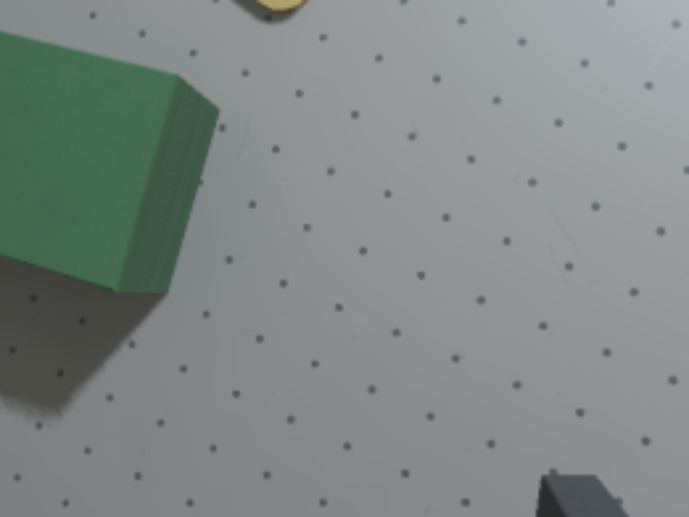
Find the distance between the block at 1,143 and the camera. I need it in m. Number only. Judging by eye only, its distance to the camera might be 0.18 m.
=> 0.203
